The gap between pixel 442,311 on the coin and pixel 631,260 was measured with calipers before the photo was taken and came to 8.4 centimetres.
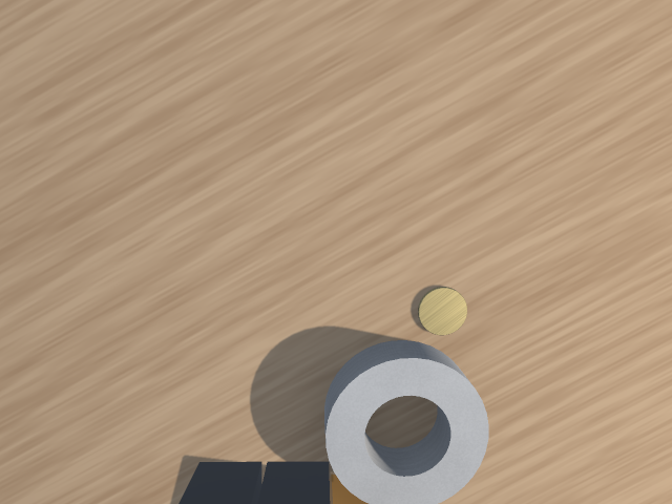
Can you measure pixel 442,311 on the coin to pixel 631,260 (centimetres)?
8.4 centimetres
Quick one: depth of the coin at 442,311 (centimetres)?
Around 20.4 centimetres
